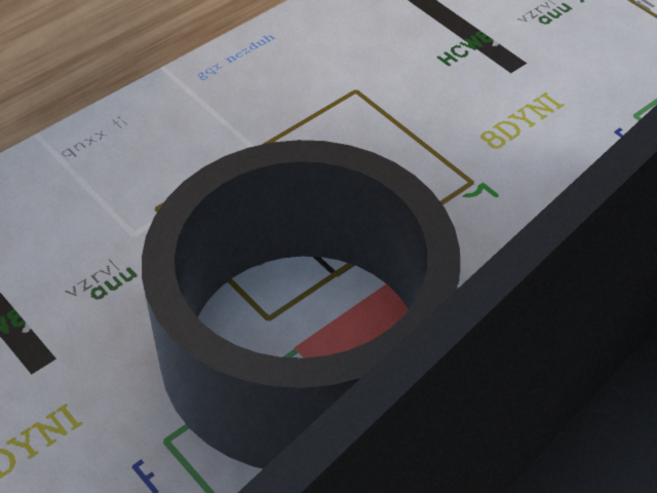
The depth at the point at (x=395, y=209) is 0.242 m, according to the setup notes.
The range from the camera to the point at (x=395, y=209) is 0.242 m.
